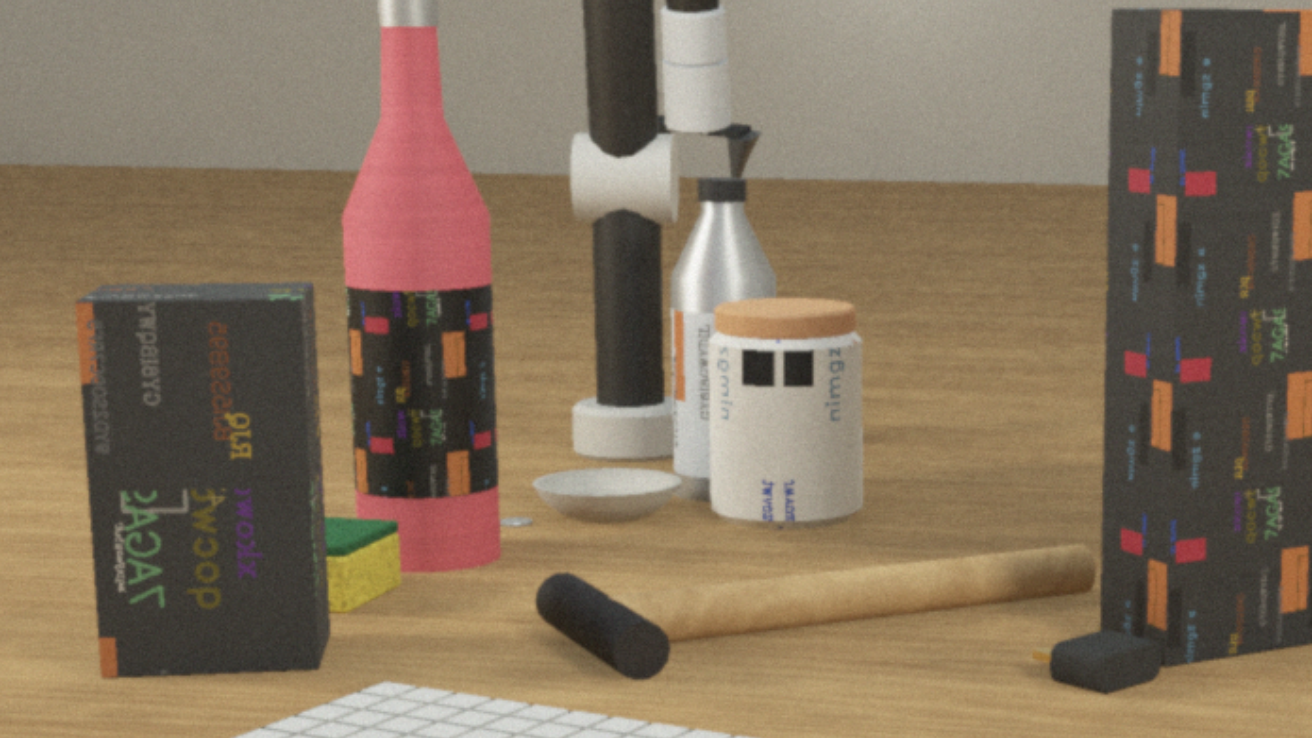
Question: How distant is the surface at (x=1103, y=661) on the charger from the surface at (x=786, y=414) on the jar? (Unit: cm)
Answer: 38.1

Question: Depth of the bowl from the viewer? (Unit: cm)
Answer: 138.6

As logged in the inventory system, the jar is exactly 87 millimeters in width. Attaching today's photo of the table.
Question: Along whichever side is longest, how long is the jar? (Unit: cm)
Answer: 13.1

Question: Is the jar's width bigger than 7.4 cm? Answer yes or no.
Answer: Yes.

